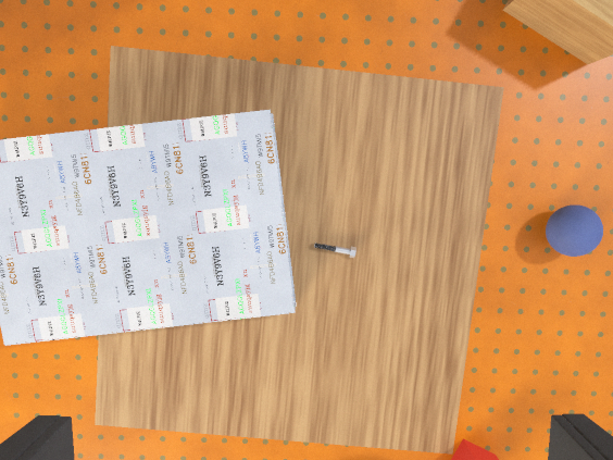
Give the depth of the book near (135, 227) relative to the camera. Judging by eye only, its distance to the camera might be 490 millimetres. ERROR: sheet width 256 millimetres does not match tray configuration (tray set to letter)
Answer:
378 millimetres
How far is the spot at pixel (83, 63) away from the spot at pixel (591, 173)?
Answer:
407 millimetres
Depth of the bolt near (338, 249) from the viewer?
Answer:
397 millimetres
